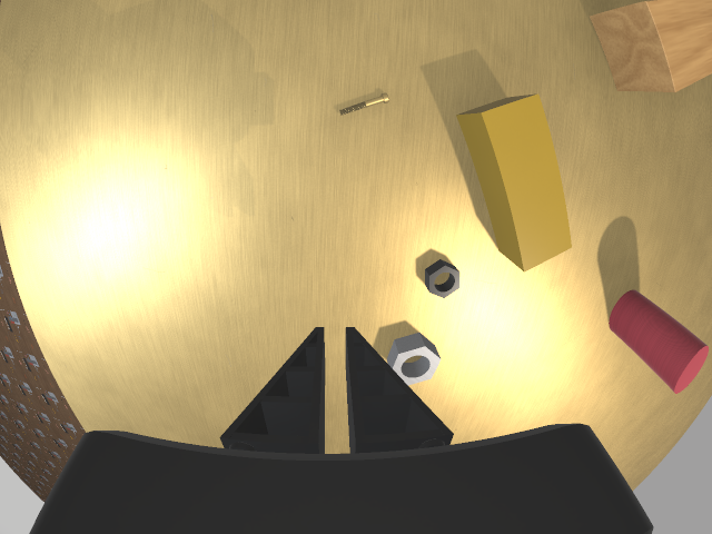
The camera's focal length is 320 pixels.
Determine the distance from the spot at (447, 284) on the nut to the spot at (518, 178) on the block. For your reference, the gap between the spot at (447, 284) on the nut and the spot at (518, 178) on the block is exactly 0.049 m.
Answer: The stated value is 0.049 m.
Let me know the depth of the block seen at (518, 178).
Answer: The depth is 0.088 m.
